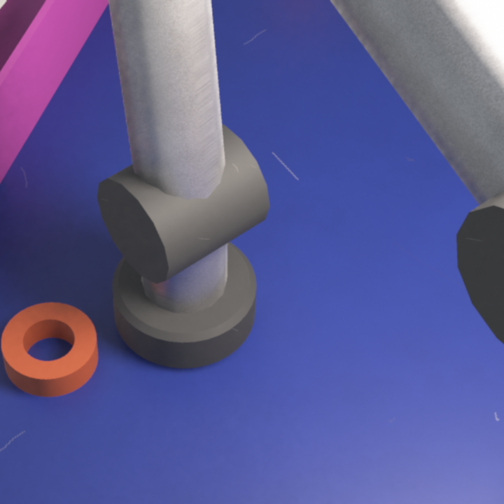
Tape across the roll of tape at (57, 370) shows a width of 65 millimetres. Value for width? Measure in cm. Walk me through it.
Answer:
Actual size = 6.5 cm (as stated)
There's nothing to calculate: the width is 6.5 cm.
